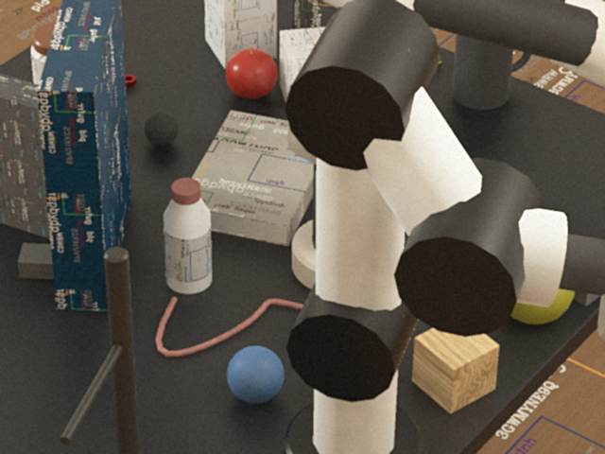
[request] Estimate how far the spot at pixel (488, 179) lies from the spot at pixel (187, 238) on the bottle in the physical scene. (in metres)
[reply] Close to 0.5 m.
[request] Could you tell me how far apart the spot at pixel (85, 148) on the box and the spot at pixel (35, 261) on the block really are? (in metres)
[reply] I'd say 0.2 m.
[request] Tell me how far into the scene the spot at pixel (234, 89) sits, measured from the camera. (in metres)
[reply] I'd say 2.4 m.
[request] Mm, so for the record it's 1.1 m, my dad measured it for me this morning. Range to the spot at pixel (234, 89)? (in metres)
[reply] That's 1.1 m.
